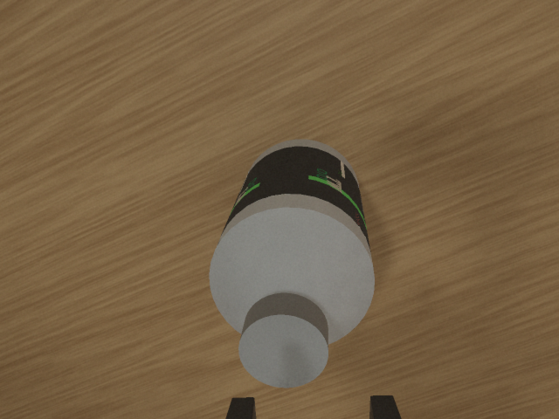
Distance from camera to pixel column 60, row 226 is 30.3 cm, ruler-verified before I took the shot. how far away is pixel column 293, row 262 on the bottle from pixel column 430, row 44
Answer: Around 14 cm
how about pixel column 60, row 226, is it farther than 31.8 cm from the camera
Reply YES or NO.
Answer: NO
